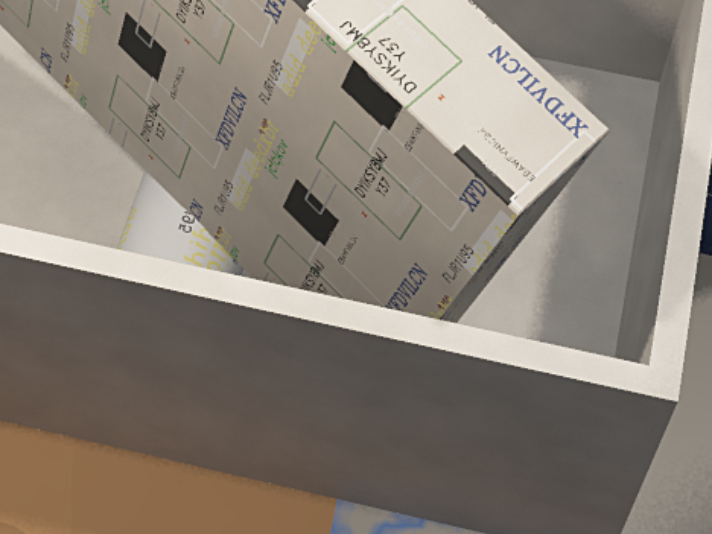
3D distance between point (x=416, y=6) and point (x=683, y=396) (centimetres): 30
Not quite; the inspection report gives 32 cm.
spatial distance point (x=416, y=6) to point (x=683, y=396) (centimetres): 32
